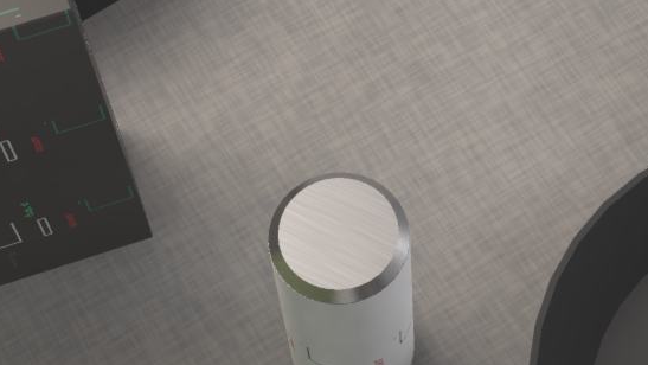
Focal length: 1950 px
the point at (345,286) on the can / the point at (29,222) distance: 0.168 metres.
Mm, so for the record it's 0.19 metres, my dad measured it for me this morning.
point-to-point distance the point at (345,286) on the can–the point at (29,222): 0.19 metres.
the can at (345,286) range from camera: 0.812 metres.
